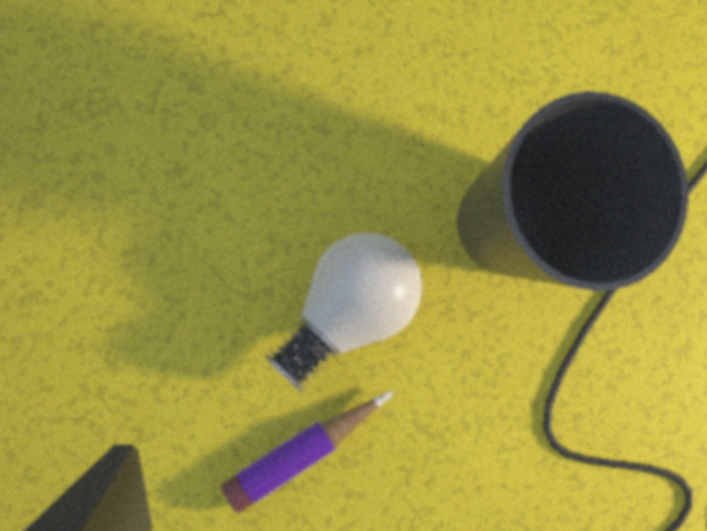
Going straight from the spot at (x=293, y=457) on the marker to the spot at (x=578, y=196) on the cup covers 7.5in.
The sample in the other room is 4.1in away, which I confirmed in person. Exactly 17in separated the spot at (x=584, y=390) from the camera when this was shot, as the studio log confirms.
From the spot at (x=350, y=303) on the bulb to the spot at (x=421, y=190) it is 3.5in.
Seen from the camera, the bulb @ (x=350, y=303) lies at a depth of 14.5in.
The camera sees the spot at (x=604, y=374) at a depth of 17.1in.
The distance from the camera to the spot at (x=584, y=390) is 17in.
